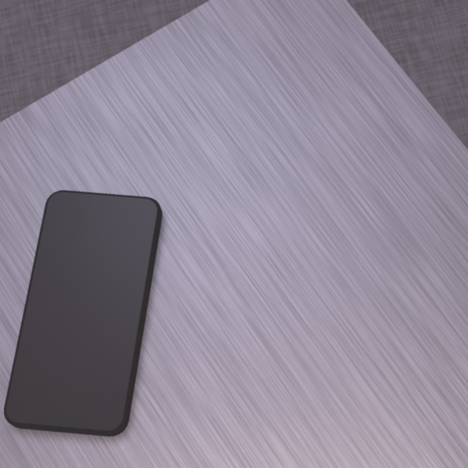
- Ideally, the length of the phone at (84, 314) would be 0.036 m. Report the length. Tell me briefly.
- It measures roughly 0.142 m.
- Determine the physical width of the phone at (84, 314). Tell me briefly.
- Approximately 0.069 m.
